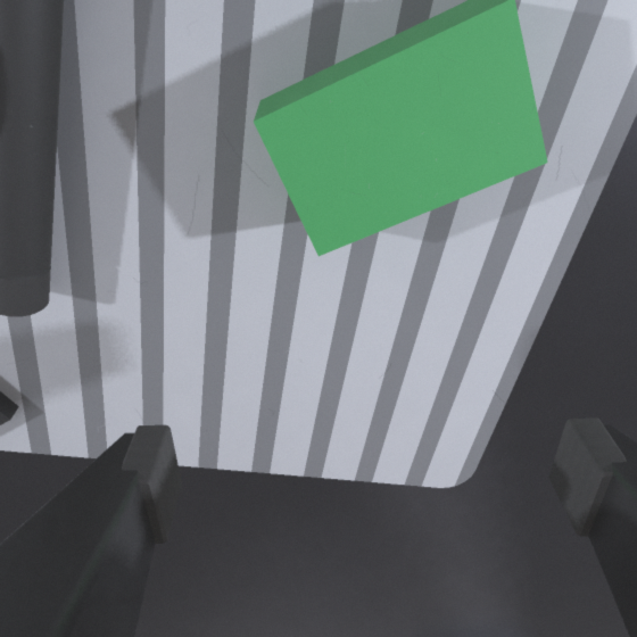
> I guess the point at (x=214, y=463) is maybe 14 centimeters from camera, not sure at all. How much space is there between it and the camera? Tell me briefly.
Depth: 21.1 centimeters.
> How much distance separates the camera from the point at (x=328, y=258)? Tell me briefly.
The depth is 16.5 centimeters.
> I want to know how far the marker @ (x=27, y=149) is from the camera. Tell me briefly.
12.9 centimeters, roughly.
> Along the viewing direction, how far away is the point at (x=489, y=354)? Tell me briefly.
Looks like 18.6 centimeters.
